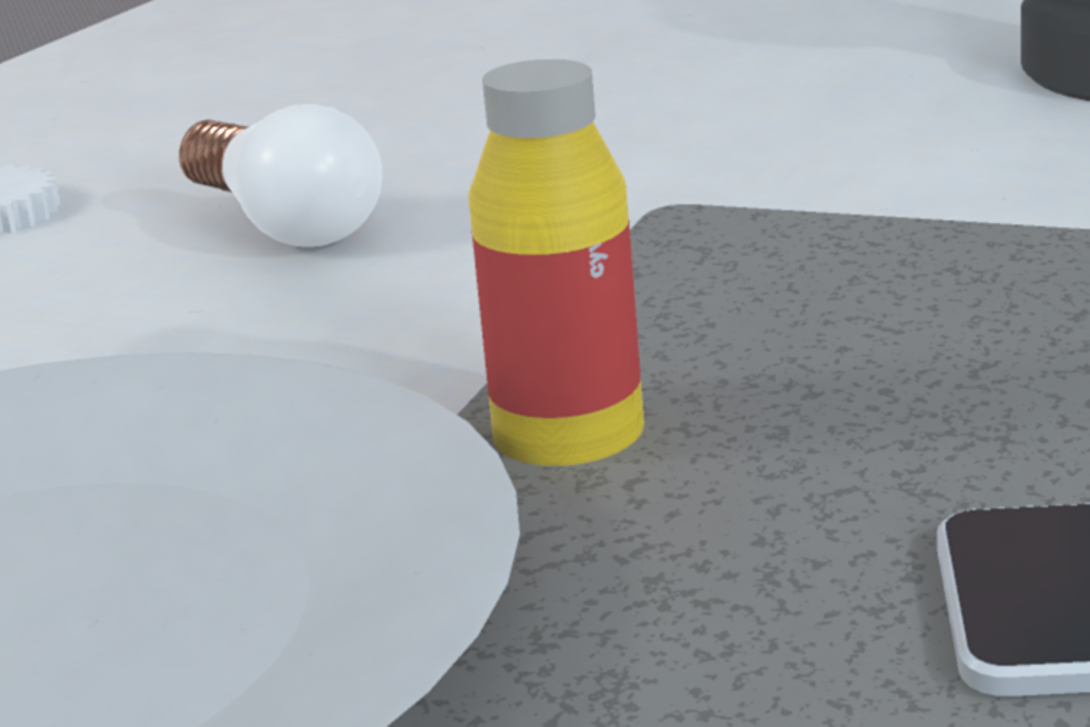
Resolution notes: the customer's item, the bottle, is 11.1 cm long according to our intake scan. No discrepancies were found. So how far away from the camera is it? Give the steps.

Real size = 11.1 cm, as given
Endpoints: (535, 59), (571, 463)
Apparent size = sqrt((571 - 535)^2 + (463 - 59)^2) = 406 px
Focal length: about 1930 px
Distance from the camera = focal length * real size / apparent size = 1930 * 11.1 / 406 = 52.8 cm
